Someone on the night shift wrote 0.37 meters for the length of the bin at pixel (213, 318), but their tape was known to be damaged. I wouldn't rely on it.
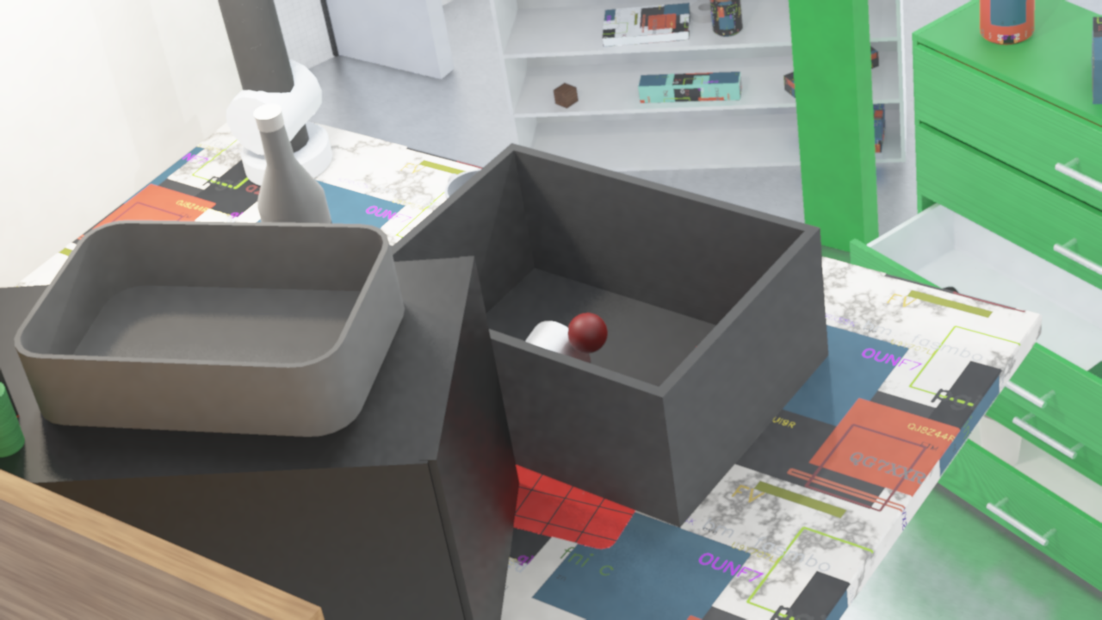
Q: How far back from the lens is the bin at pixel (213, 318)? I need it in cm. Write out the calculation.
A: Actual size ≈ 33.0 cm
Edge pixels: (22, 324), (395, 331)
Size in the image = √((395 - 22)² + (331 - 324)²) = 373 px
Focal length ≈ 1970 px
Depth = focal length × actual size / size in the image = 1970 × 33.0 / 373 = 174.3 cm
